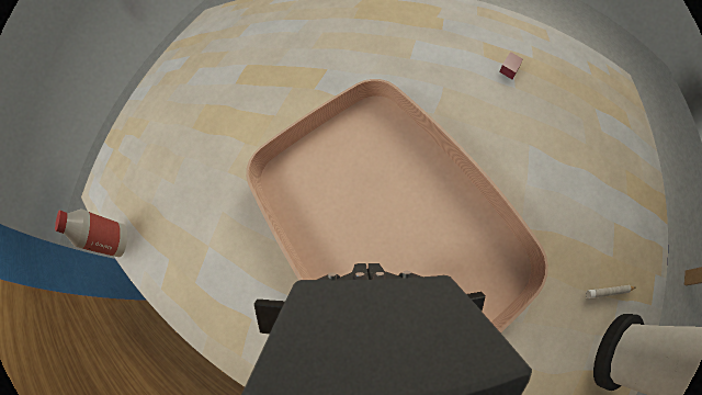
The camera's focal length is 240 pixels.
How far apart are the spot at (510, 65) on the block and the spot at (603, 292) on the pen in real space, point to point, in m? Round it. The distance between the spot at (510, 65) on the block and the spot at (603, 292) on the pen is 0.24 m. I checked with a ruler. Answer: 0.24 m
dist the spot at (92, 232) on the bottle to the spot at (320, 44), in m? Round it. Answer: 0.36 m
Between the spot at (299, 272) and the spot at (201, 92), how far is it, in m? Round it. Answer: 0.29 m
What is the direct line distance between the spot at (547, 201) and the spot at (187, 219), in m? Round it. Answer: 0.34 m
